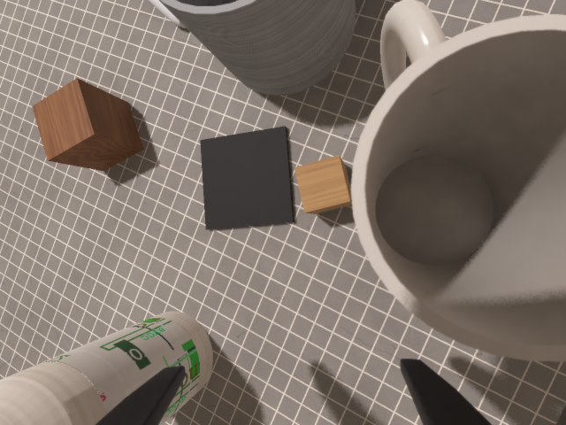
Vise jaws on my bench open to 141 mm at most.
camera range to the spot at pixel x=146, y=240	224 mm
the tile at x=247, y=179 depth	196 mm
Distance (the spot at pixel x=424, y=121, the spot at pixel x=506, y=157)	47 mm
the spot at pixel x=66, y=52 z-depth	254 mm
